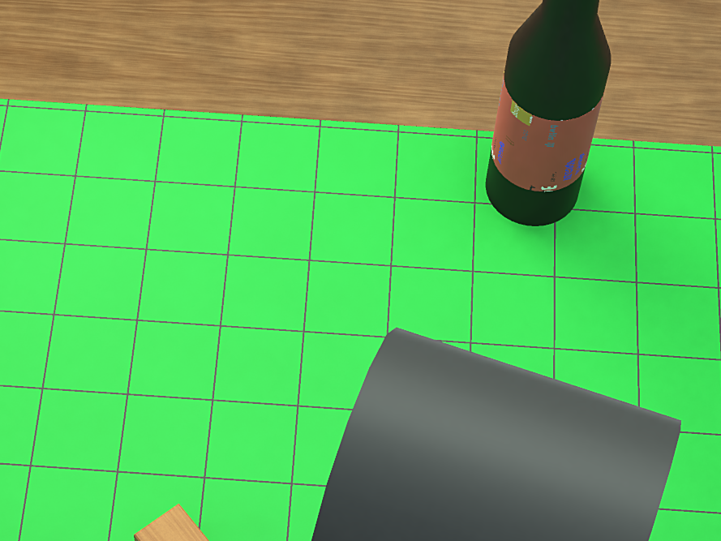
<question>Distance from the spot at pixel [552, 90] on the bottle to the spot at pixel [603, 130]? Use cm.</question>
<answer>Approximately 132.1 centimetres.</answer>
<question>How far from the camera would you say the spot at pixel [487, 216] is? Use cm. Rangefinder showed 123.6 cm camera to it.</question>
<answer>123.6 centimetres.</answer>
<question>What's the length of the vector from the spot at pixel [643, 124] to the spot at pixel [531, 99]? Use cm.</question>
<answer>Approximately 131.9 centimetres.</answer>
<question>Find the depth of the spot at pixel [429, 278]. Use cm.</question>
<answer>Approximately 121.1 centimetres.</answer>
